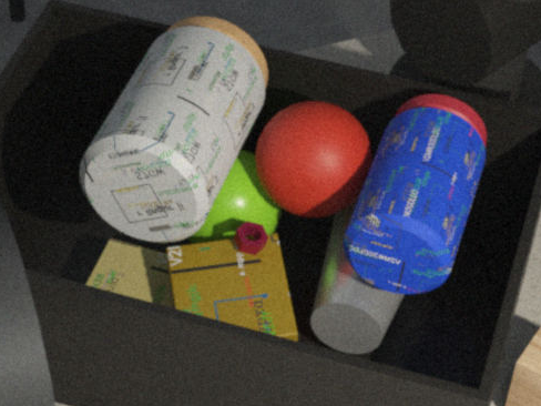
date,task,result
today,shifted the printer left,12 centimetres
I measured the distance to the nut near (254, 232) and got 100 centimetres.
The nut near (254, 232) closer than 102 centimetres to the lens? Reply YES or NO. YES.
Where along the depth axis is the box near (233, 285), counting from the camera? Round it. That's 98 centimetres.
